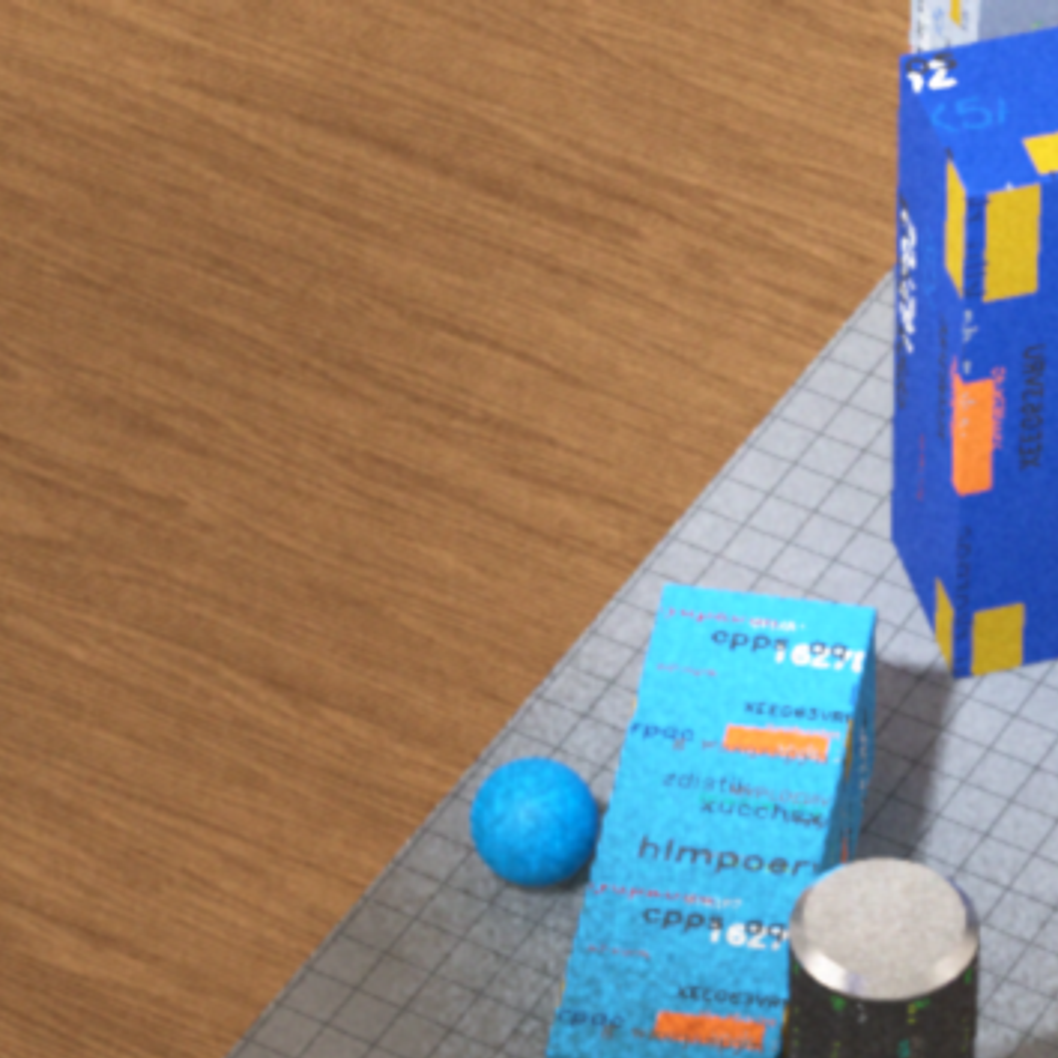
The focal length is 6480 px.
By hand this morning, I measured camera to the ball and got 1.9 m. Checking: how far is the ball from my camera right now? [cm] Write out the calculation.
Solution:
Distance ≈ 190.0 cm (given)
No estimate is needed, so the answer is 190.0 cm.
